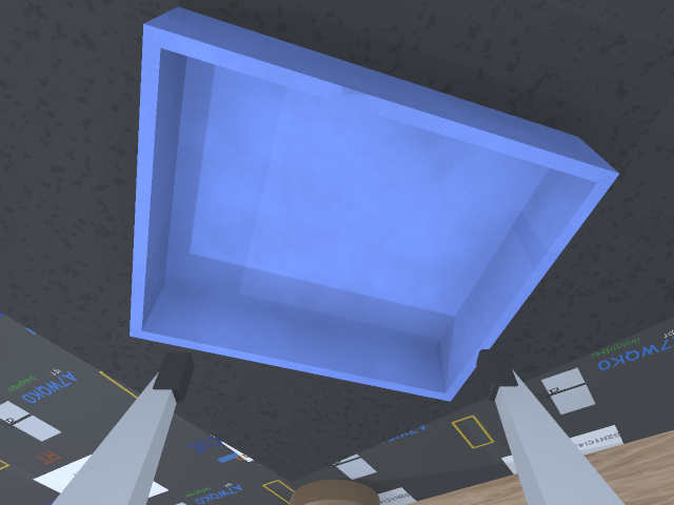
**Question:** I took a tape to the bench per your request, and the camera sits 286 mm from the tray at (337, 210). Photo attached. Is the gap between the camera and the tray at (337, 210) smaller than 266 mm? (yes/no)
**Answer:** No.

